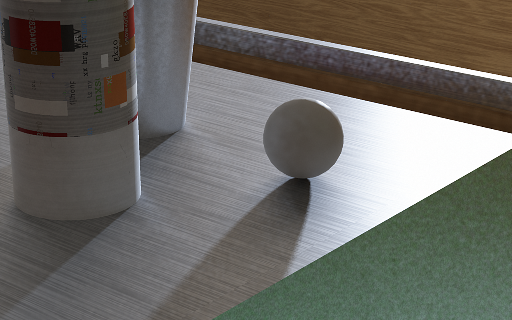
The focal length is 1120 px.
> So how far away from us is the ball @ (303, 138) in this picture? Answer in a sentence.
Seen from the camera, the ball @ (303, 138) lies at a depth of 535 mm.
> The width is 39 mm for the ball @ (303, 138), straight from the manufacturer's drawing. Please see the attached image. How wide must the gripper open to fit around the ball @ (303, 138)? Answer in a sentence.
The span of the ball @ (303, 138) from edge to edge is 39 mm.
